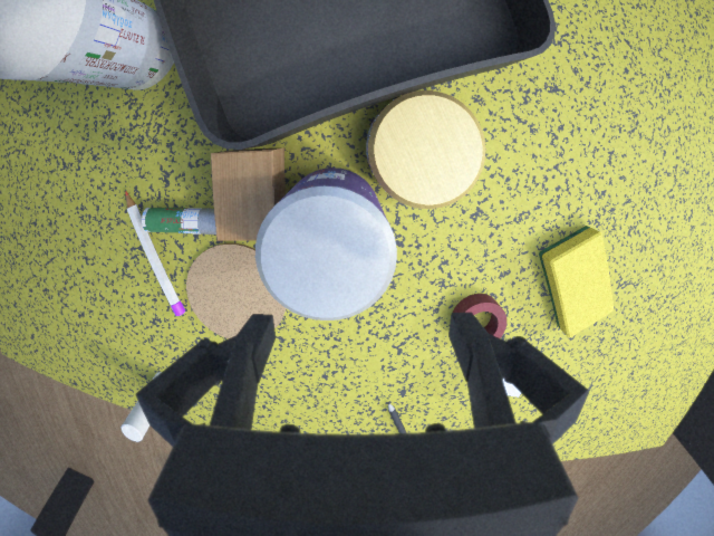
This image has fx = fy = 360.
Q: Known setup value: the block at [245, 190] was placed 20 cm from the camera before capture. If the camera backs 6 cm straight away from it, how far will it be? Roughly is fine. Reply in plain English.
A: That comes to 26 cm.
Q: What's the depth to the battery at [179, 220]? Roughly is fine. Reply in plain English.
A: The depth is 23 cm.
